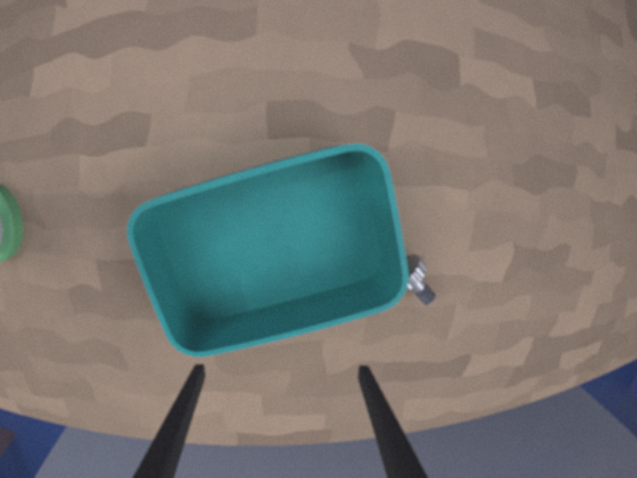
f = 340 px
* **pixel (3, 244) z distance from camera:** 24.9 cm.
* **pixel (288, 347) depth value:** 34 cm.
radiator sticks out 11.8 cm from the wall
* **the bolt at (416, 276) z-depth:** 29.9 cm.
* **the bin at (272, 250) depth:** 31 cm.
